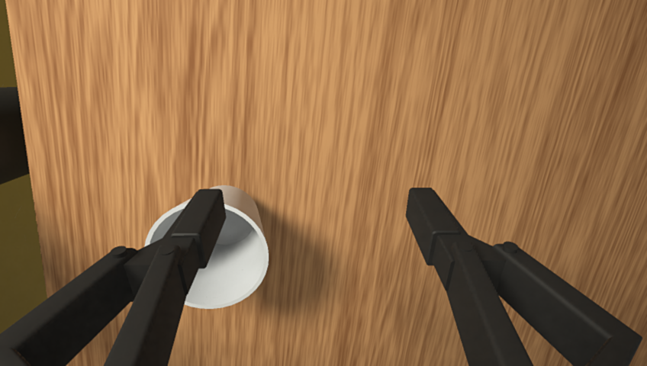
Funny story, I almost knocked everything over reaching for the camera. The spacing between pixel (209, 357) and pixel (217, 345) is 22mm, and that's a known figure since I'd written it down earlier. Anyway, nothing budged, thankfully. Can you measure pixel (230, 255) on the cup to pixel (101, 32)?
257mm
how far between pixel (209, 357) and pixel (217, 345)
You said it's 22mm.
